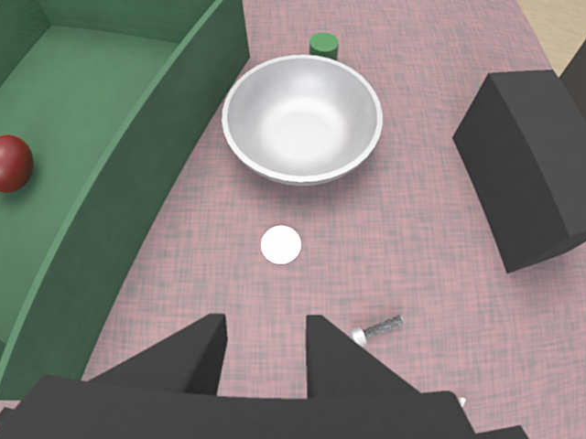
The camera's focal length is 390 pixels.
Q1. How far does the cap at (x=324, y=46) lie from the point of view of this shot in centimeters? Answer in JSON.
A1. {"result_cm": 26.1}

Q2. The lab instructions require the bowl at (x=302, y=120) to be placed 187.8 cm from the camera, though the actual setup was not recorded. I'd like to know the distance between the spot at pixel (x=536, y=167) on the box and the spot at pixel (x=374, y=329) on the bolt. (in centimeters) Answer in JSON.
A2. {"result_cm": 12.2}

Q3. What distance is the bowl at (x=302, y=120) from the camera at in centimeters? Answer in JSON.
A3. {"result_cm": 26.2}

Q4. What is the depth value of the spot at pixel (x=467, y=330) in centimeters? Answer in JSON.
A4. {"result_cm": 21}

